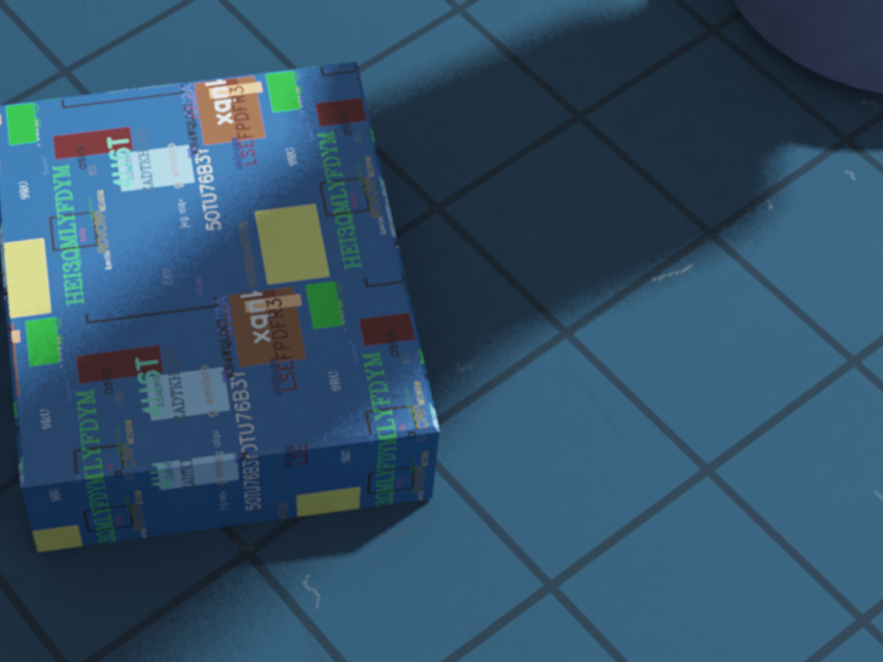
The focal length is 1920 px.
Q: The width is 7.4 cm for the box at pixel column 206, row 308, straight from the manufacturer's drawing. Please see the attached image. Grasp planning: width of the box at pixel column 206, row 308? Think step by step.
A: Physical size: about 7.4 cm (from the question)
No estimate is needed, so the answer is 7.4 cm.
